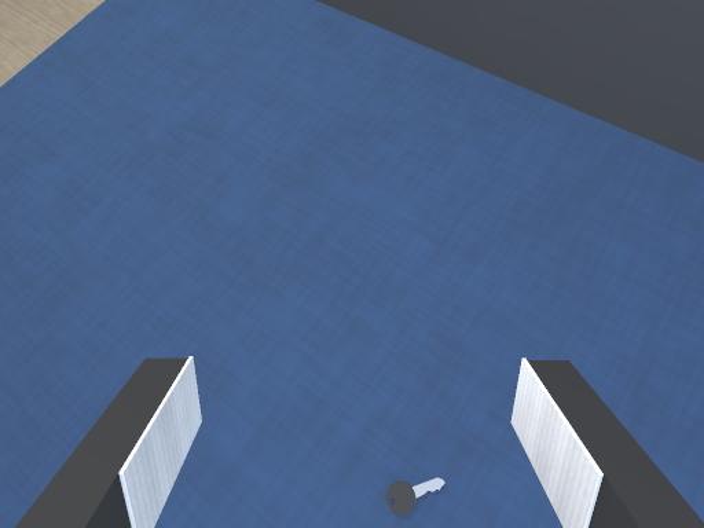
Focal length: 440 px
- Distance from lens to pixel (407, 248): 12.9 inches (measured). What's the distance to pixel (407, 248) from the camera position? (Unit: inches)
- That's given as 12.9 inches.
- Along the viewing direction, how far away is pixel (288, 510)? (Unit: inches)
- The depth is 10.5 inches.
